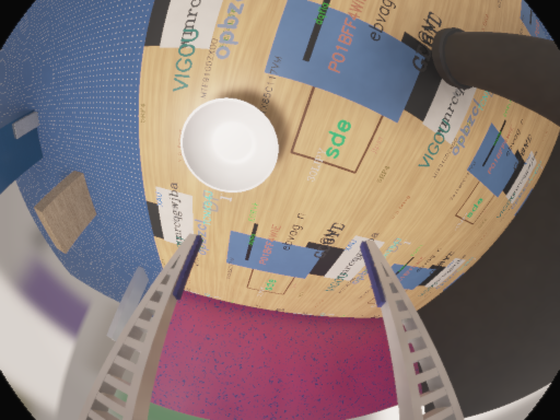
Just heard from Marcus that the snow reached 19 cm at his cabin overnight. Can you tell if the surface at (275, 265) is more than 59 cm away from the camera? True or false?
False
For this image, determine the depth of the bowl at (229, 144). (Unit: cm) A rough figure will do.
25 cm
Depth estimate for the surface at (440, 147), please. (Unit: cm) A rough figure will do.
23 cm
